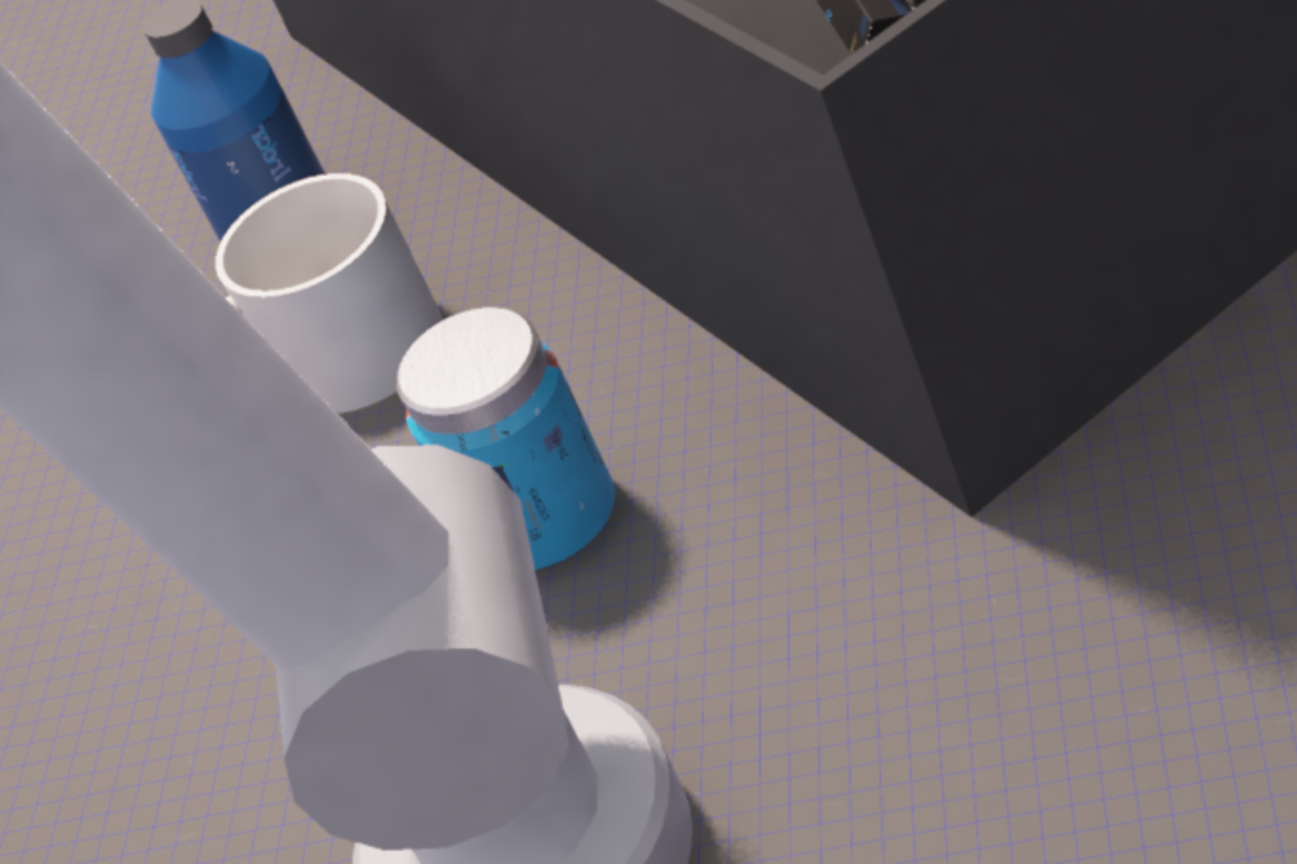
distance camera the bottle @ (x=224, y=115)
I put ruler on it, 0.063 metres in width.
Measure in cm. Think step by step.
Physical size = 6.3 cm, as given
Edges: (165, 138), (276, 78)
Size in the image = sqrt((276 - 165)**2 + (138 - 78)**2) = 126 px
Focal length ~ 2600 px
Depth = focal length * physical size / size in the image = 2600 * 6.3 / 126 = 130.0 cm
